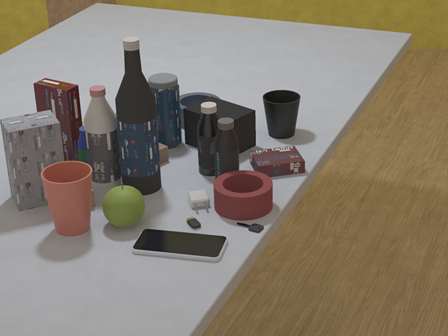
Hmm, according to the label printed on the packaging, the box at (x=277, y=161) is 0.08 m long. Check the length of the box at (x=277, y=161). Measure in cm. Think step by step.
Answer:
True span ≈ 8.0 cm, as given
So the length is 8.0 cm.
